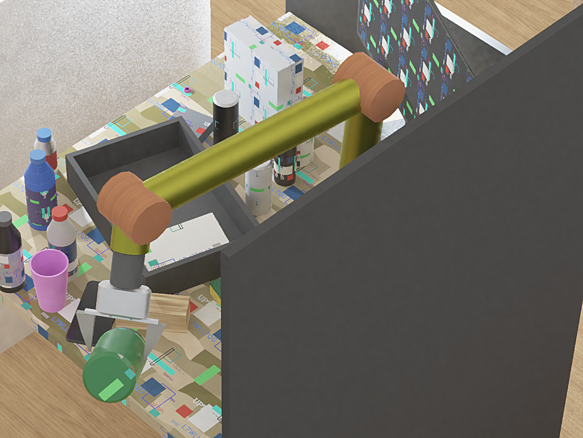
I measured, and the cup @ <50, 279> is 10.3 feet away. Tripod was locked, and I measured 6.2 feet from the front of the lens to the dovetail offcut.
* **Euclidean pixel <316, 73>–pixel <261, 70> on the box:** 0.7 feet
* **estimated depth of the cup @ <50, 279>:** 10.3 feet
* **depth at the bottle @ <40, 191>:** 10.7 feet
